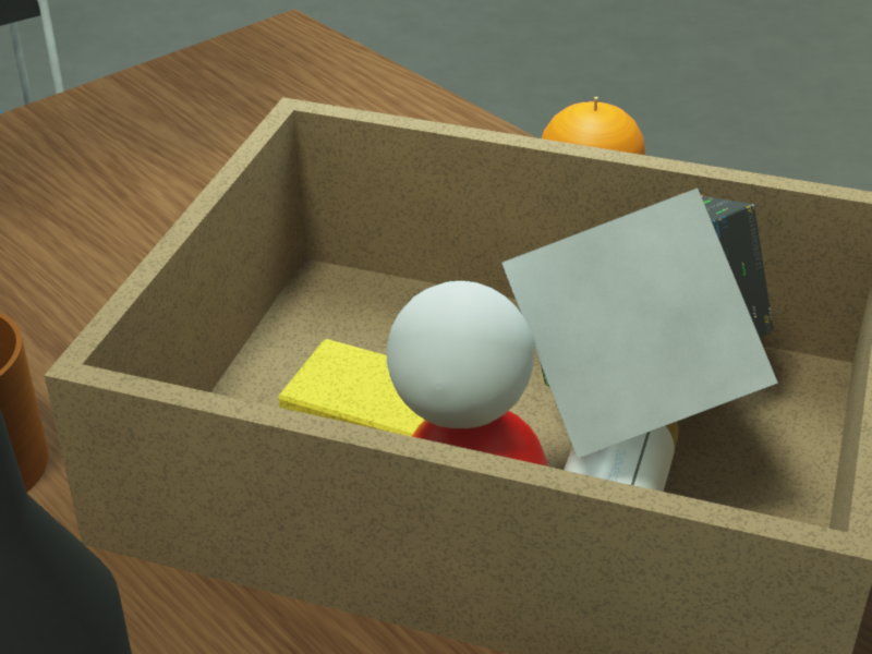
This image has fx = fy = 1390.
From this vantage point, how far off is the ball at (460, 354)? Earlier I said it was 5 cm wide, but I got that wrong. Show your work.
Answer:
Real size: about 7.2 cm
Edge pixels: (387, 354), (533, 354)
Apparent size = 533 - 387 = 146 px
Depth = focal length * real size / apparent size = 1390 * 7.2 / 146 = 68.5 cm
